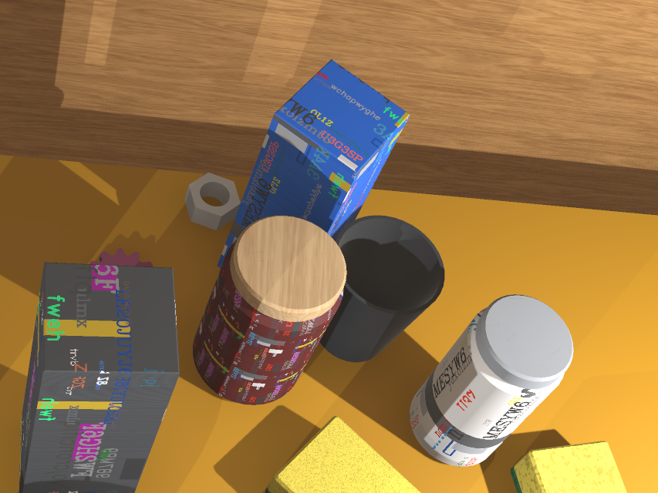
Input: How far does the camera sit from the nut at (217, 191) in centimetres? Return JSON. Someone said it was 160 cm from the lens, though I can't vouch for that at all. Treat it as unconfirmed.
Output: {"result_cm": 93}
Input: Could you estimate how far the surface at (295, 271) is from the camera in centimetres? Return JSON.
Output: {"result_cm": 74.8}
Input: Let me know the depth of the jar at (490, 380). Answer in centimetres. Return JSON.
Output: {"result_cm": 75.8}
